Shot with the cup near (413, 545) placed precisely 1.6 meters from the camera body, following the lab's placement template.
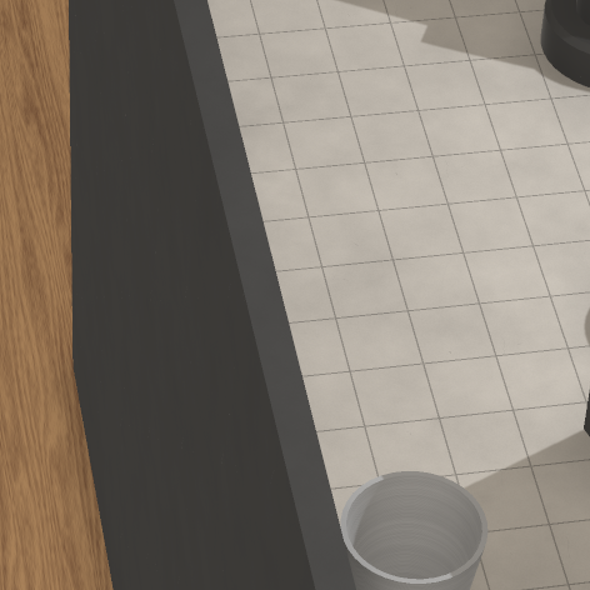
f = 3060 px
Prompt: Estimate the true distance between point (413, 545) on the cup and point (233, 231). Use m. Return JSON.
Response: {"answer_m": 0.2}

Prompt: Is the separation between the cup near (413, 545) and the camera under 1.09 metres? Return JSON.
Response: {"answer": false}

